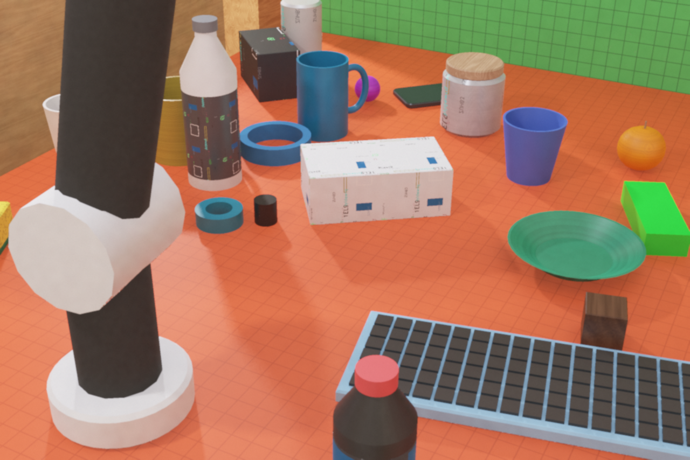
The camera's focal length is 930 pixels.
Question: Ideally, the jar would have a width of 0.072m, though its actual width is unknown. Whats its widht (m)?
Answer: 0.085m

